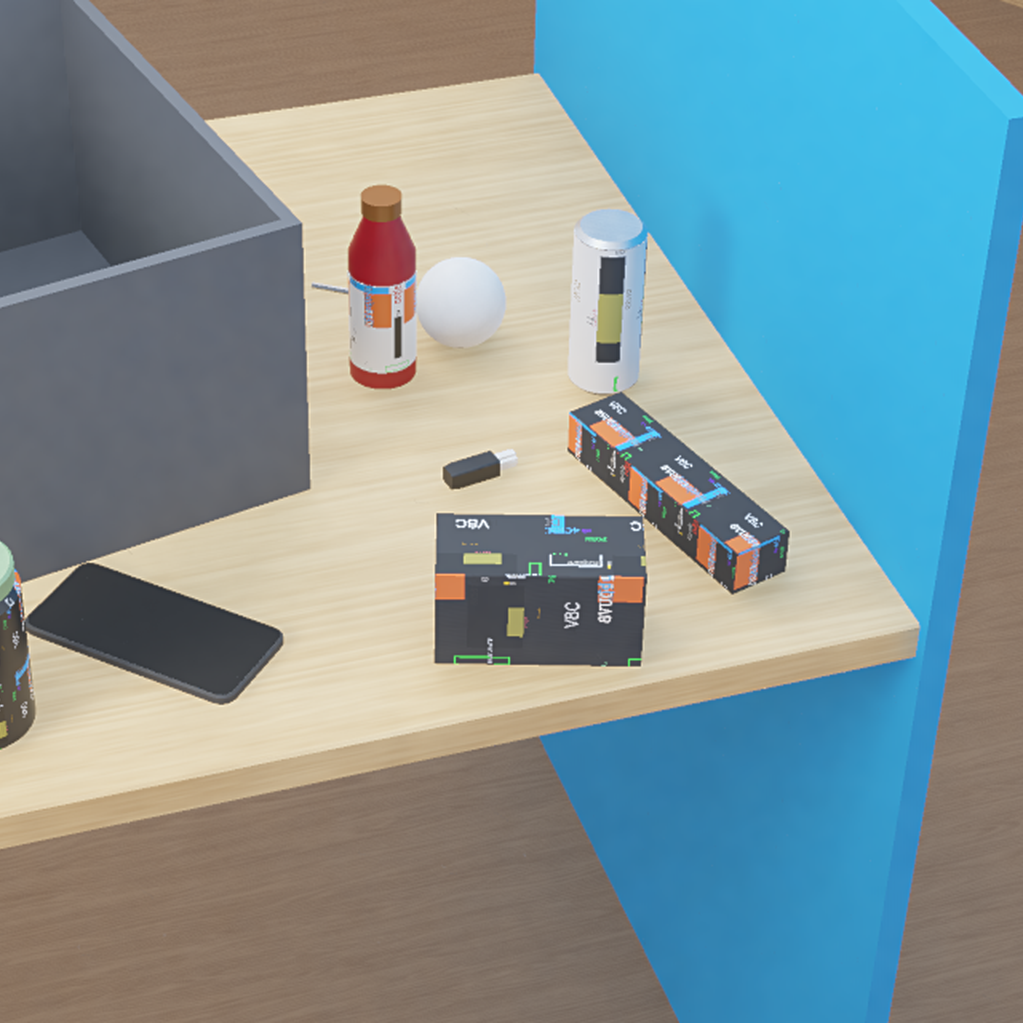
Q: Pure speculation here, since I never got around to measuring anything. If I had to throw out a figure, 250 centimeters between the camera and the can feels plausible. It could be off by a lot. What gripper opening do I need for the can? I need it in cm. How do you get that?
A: Distance from the camera ≈ 189.6 cm
Opposite edges: (571, 300), (642, 303)
Apparent size = √((642 - 571)² + (303 - 300)²) = 71 px
Focal length ≈ 2610 px
Actual size = distance from the camera · apparent size / focal length = 189.6 · 71 / 2610 = 5.2 cm
